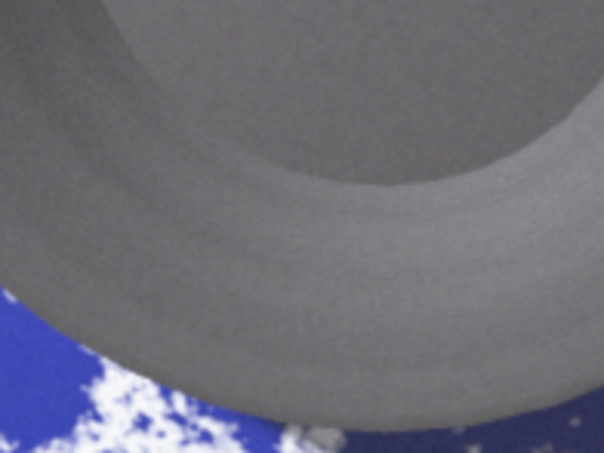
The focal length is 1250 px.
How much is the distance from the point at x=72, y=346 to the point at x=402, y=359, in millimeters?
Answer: The distance is about 67 mm.
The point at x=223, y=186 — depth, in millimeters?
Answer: The point at x=223, y=186 sits about 212 mm away.
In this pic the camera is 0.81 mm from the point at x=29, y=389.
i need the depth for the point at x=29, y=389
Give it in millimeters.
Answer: 0.81 mm can't be right. It looks like about 243 mm.
